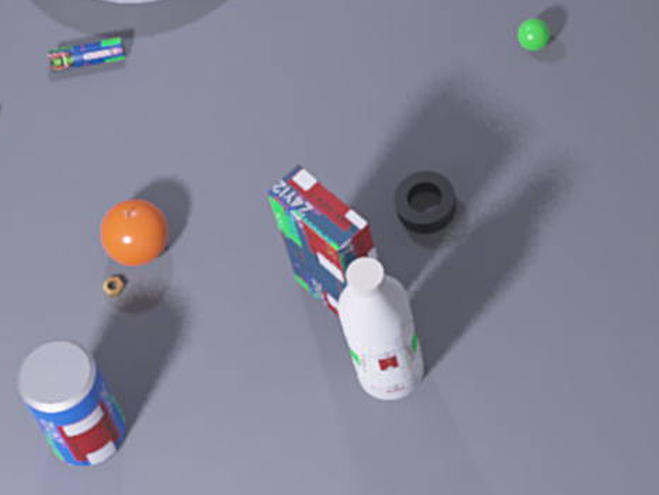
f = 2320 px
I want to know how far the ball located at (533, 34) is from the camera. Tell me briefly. Looks like 2.15 m.
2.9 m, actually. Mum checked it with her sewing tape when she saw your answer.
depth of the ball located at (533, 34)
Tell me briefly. 2.9 m.
